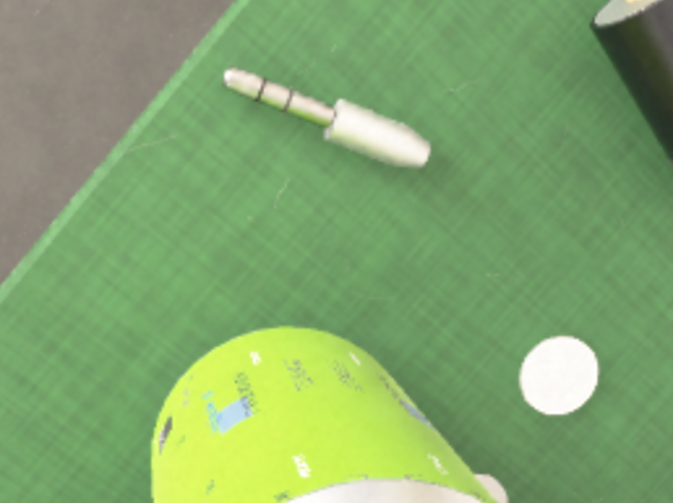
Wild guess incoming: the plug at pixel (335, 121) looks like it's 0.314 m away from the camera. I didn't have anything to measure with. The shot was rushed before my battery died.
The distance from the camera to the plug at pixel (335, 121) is 0.245 m.
